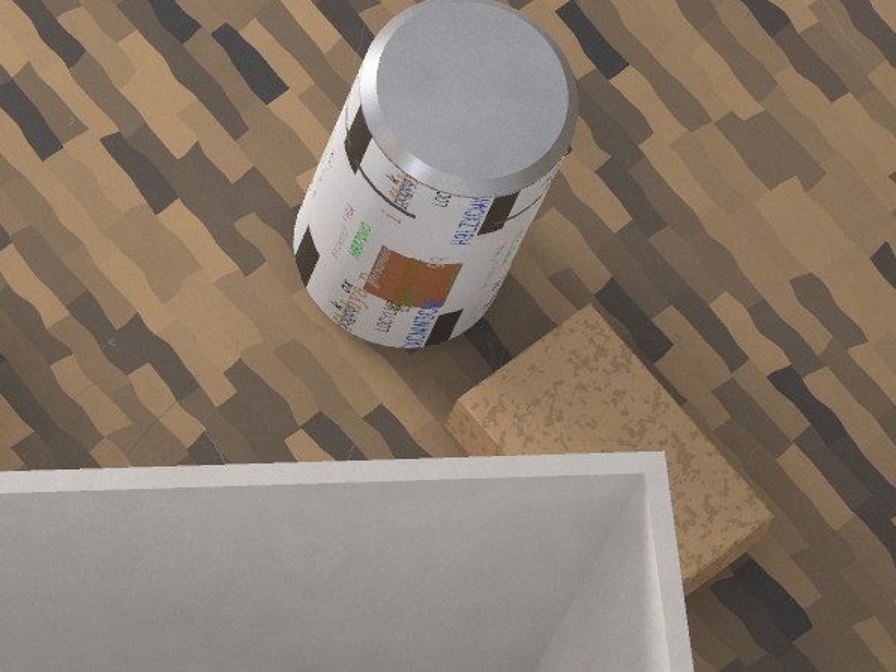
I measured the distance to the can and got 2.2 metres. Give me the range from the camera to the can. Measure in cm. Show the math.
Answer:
Distance = 220.0 cm, as given
Answer: 220.0 cm
